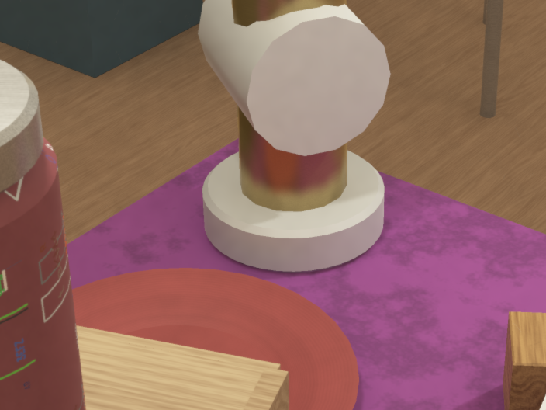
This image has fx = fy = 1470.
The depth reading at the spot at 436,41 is 286 cm.
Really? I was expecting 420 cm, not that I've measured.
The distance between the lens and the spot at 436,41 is 286 cm.
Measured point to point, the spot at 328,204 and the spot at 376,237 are 4 cm apart.
